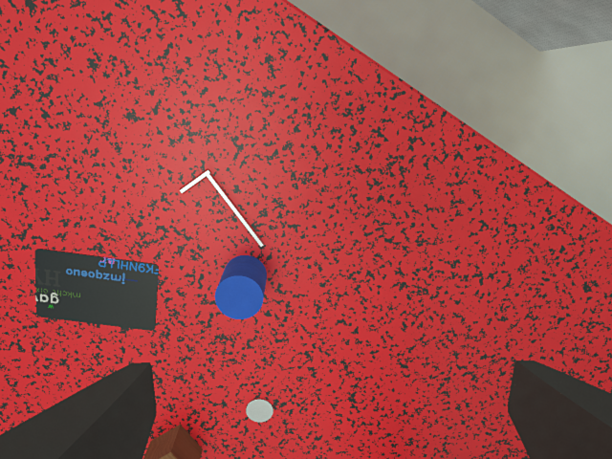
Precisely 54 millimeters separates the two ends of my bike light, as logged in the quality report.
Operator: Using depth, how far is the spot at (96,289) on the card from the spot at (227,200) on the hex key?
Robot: The Euclidean distance from the spot at (96,289) on the card to the spot at (227,200) on the hex key measures 118 millimeters.
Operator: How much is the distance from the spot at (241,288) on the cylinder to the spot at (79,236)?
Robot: A string stretched from the spot at (241,288) on the cylinder to the spot at (79,236) would measure 124 millimeters.
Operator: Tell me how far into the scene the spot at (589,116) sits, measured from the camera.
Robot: In camera coordinates, the spot at (589,116) has a depth of 1111 millimeters.
